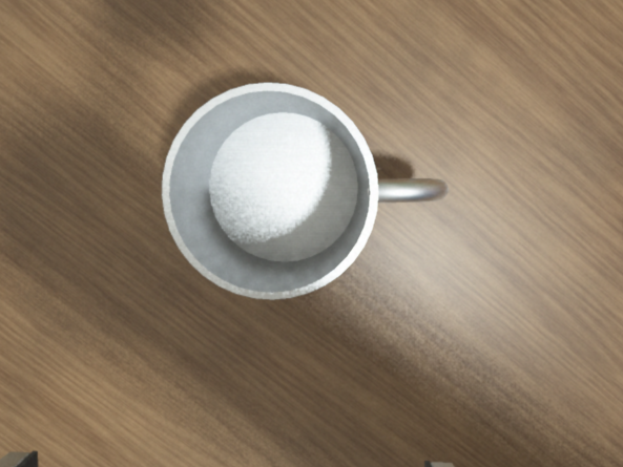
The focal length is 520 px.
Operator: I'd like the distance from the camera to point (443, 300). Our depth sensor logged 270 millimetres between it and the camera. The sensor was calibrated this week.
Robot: 270 millimetres.
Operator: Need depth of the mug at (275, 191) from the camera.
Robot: 262 millimetres.
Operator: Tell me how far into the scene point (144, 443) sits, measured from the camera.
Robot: 282 millimetres.
